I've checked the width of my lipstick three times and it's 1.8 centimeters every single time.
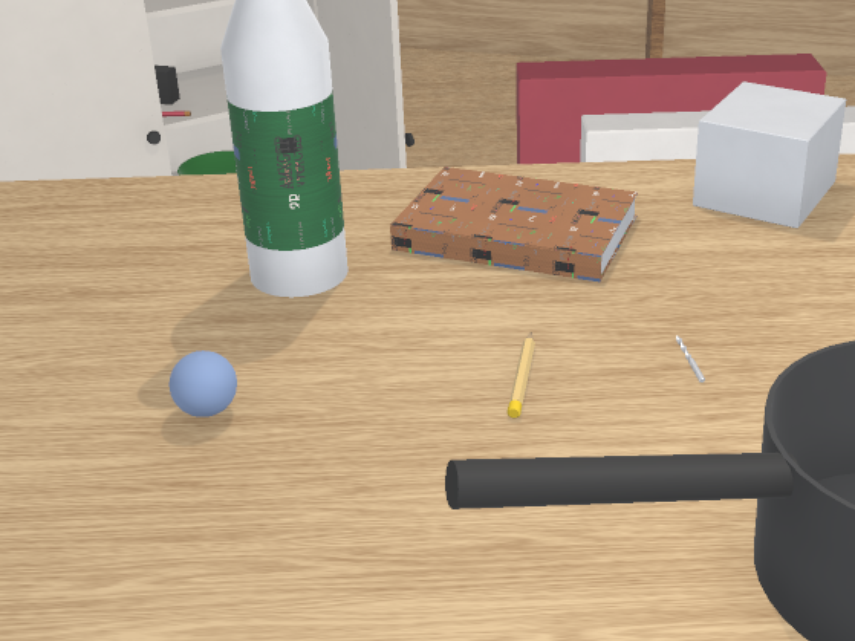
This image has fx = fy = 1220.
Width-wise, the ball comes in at 4.1 centimeters.
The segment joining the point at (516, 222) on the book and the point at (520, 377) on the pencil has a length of 20.1 centimeters.
